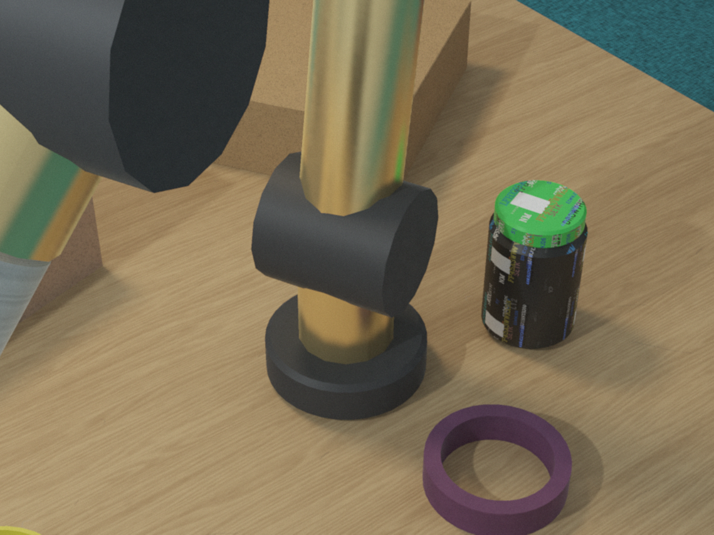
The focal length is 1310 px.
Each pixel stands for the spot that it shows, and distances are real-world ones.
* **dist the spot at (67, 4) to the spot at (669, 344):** 723 mm.
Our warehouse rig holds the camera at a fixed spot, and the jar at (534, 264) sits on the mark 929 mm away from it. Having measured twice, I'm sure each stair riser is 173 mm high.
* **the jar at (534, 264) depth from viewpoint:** 929 mm.
